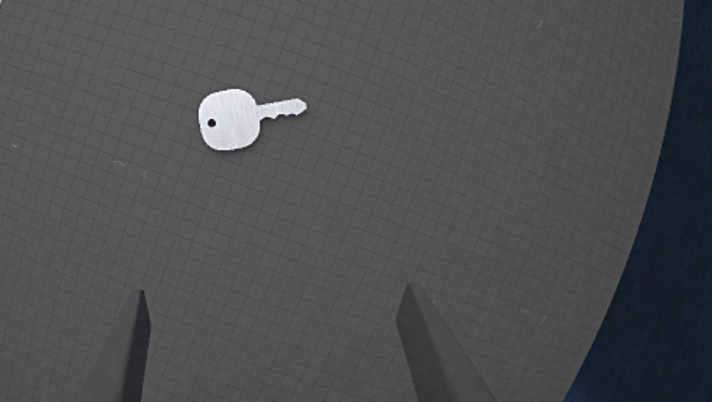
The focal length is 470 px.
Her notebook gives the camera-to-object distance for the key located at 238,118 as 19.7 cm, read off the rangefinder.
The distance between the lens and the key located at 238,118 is 19.7 cm.
